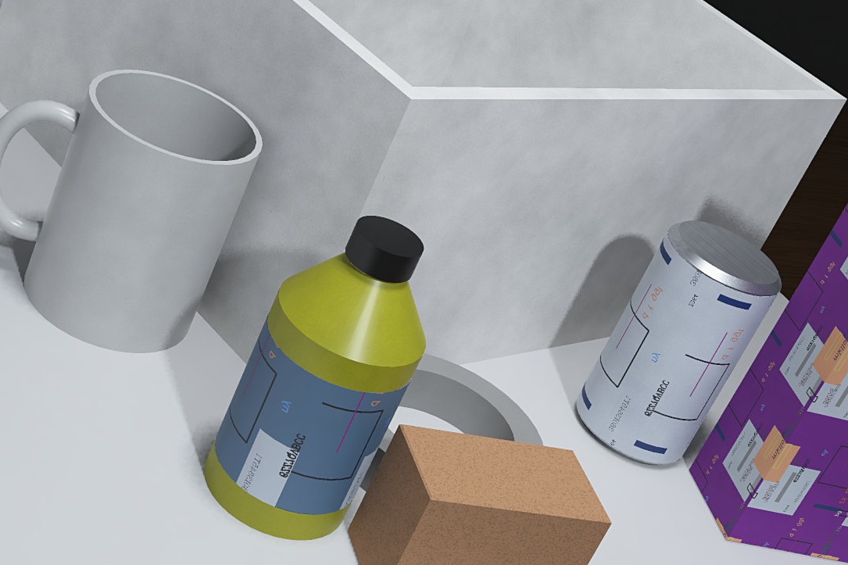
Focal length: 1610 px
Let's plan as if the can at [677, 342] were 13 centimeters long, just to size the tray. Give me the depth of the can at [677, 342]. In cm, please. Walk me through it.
Actual size ≈ 13.3 cm
Edges: (616, 453), (737, 235)
Size in the image = √((737 - 616)² + (453 - 235)²) = 249 px
Depth = focal length · actual size / size in the image = 1610 · 13.3 / 249 = 86.0 cm
